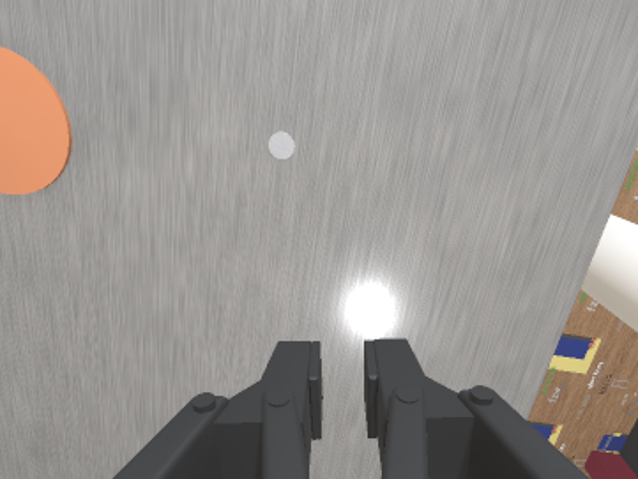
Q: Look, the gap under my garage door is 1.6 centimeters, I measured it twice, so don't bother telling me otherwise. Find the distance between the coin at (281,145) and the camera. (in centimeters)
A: ~32.1 centimeters.
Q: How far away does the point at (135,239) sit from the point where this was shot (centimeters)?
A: ~35 centimeters.
